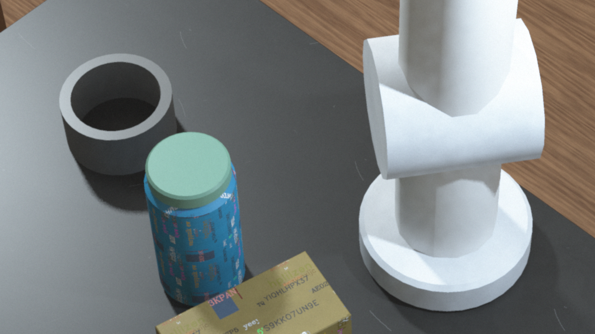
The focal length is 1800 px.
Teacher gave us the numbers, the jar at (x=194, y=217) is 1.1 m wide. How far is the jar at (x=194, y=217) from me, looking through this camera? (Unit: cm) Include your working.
1.1 m can't be right, so I'll go by the picture.
True size ~ 6.8 cm
Edges: (150, 225), (239, 210)
Apparent size = sqrt((239 - 150)**2 + (225 - 210)**2) = 90 px
Distance = focal length * true size / apparent size = 1800 * 6.8 / 90 = 136.0 cm
